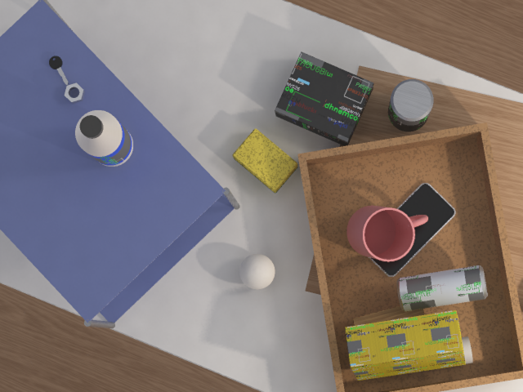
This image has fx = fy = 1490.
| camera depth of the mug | 237 centimetres |
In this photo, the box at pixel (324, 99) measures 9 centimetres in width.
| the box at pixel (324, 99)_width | 9 centimetres |
